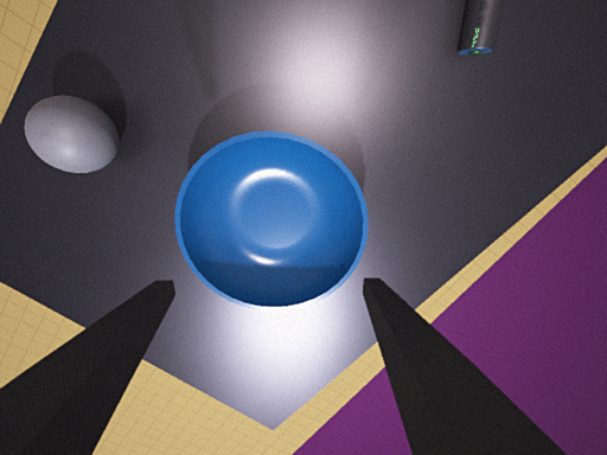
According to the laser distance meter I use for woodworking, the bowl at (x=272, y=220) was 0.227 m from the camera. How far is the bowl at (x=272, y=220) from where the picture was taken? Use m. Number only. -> 0.227
